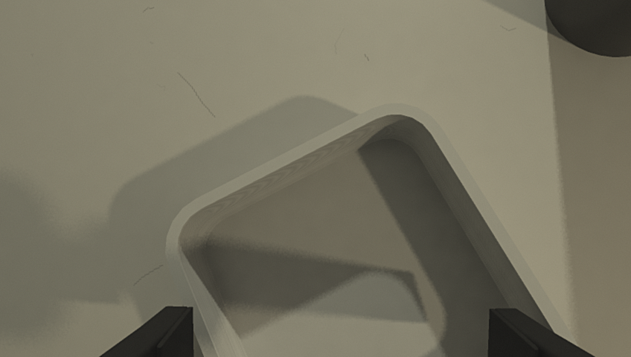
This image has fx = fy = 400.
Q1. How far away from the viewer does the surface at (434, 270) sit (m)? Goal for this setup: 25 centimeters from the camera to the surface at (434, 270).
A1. Close to 0.183m.

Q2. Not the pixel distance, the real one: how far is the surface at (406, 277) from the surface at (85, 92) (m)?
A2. roughly 0.198m

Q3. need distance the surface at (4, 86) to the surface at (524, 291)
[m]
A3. Somewhere around 0.285m.

